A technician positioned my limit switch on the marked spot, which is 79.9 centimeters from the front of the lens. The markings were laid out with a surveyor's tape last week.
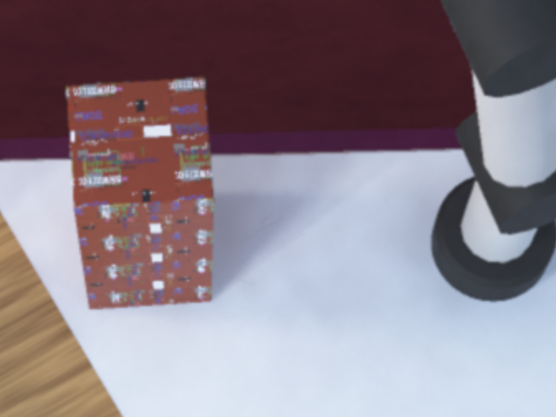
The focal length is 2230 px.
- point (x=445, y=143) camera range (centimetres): 206.9
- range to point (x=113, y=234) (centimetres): 124.3
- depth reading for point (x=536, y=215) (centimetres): 125.2
